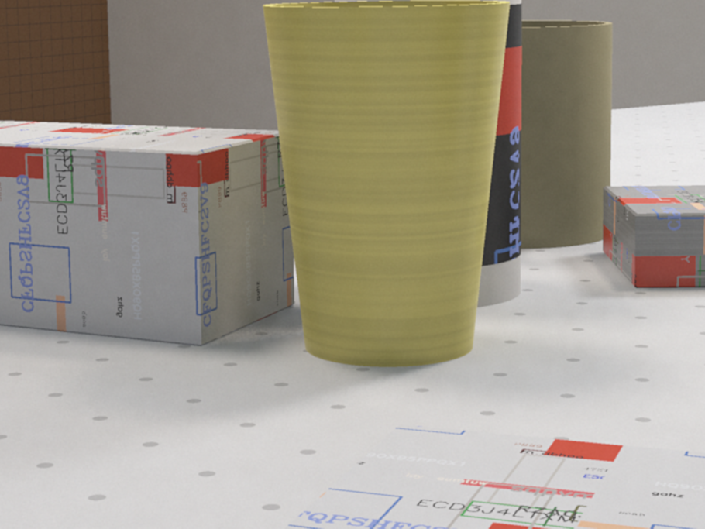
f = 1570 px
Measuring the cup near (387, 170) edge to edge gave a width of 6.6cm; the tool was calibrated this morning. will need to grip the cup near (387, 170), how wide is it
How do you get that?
True size = 6.6 cm (given)
Answer: 6.6 cm
